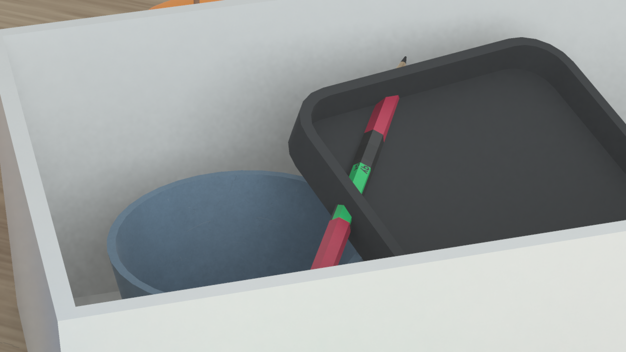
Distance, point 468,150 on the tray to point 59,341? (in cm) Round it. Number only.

20

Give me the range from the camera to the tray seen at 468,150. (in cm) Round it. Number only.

73

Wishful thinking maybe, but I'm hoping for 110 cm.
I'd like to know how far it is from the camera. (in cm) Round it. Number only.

73

